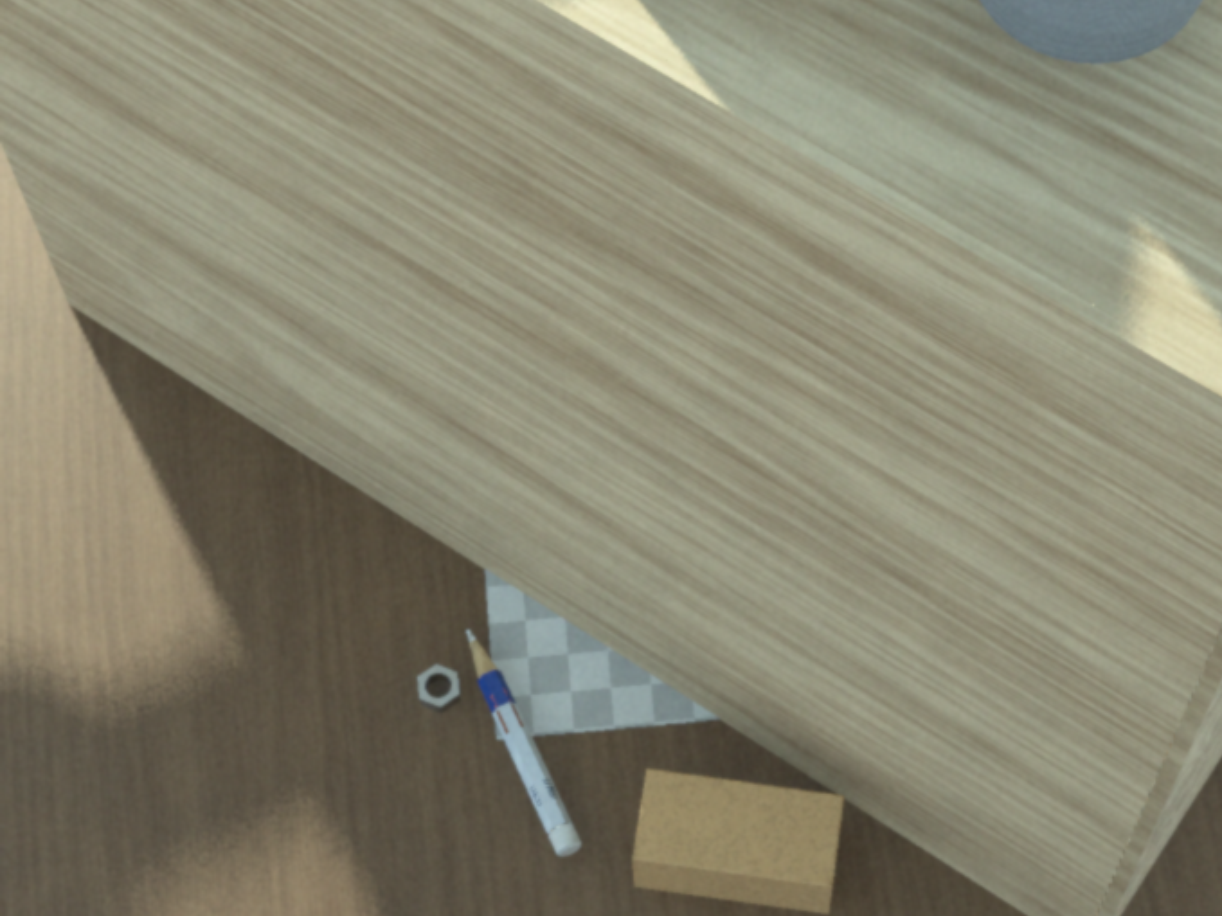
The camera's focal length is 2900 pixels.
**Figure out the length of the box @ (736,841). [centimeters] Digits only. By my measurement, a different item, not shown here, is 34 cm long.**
7.7

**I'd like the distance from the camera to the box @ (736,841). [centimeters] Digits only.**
111.7

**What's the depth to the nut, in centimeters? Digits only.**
118

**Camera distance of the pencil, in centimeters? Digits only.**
116

